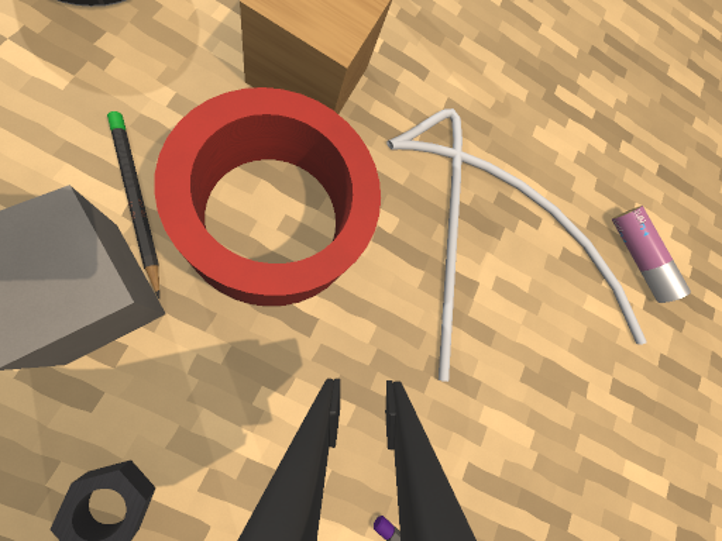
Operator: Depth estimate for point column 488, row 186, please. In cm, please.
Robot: 27.2
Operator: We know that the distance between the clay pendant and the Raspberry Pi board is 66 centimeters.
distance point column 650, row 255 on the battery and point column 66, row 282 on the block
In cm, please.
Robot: 34.6
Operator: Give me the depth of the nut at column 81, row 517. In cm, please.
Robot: 17.1
